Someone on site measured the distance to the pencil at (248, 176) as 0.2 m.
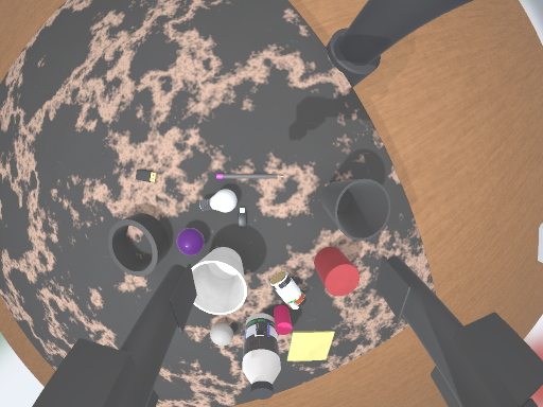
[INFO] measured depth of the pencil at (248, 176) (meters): 0.2
